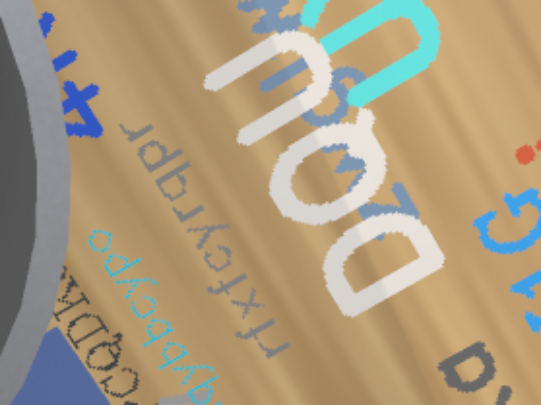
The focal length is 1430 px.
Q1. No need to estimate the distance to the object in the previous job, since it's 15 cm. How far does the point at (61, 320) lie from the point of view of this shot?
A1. 21.1 cm

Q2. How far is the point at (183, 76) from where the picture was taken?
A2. 20.3 cm

